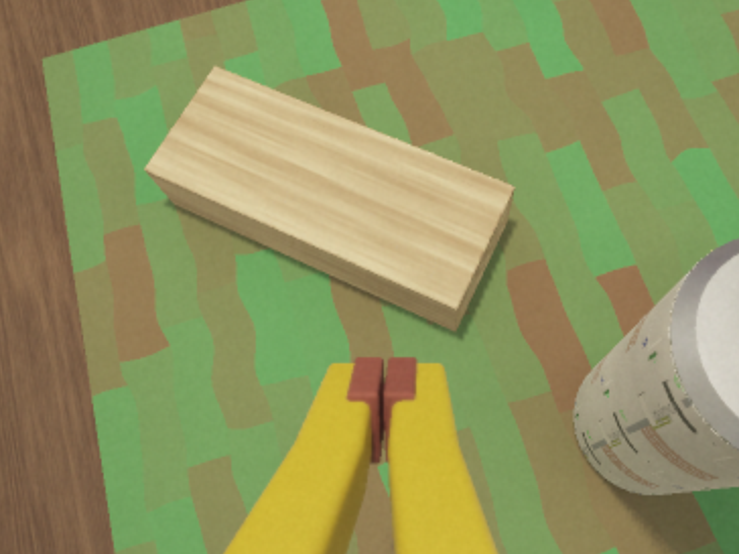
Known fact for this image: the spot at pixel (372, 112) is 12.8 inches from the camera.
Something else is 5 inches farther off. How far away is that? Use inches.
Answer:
17.8 inches
